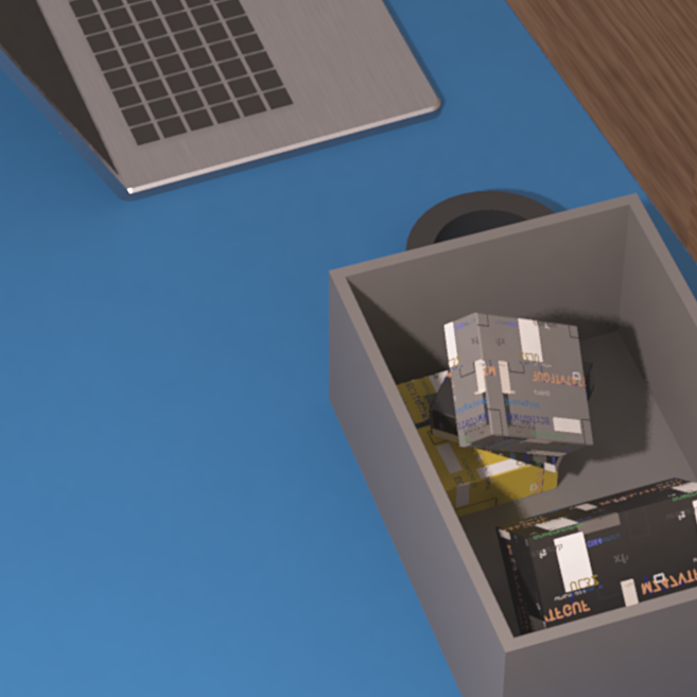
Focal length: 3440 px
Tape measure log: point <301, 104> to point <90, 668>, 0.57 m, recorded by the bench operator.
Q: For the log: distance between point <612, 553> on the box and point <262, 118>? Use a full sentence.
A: Measured point to point, point <612, 553> on the box and point <262, 118> are 0.57 m apart.
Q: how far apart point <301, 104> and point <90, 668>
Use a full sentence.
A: The direct distance between point <301, 104> and point <90, 668> works out to 0.57 m.
